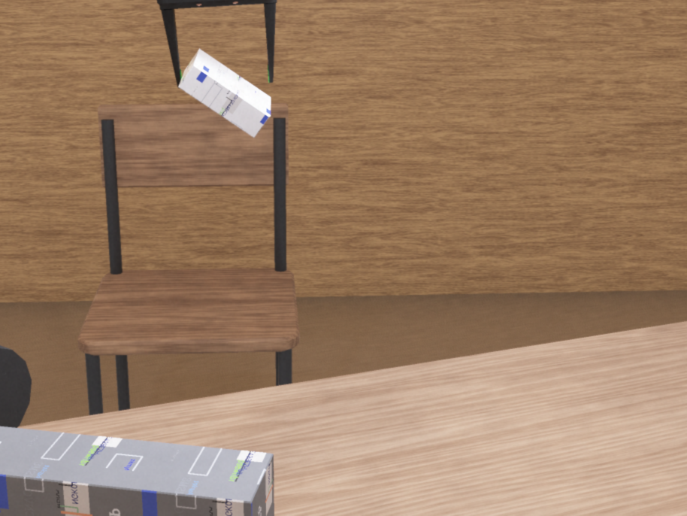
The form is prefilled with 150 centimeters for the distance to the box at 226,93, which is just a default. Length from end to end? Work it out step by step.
Depth ≈ 97.8 cm
Edges: (187, 67), (266, 120)
Size in the image = √((266 − 187)² + (120 − 67)²) = 95 px
Focal length ≈ 1030 px
Real size = depth × size in the image / focal length = 97.8 × 95 / 1030 = 9.0 cm
